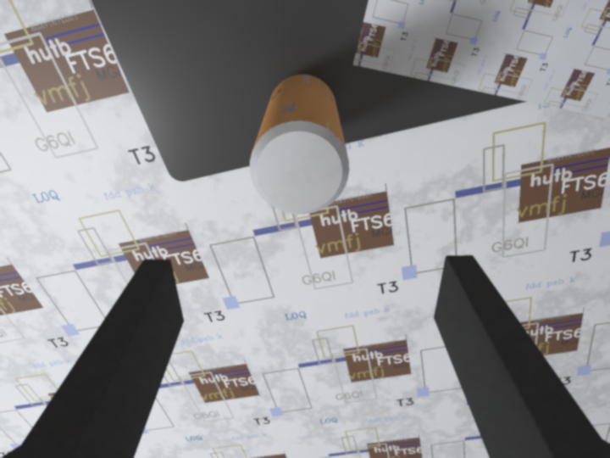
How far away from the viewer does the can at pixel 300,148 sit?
Roughly 205 mm.

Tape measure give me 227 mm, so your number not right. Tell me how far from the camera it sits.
227 mm.

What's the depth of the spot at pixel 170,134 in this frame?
That's 375 mm.

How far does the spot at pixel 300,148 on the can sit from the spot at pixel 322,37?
I get 155 mm.

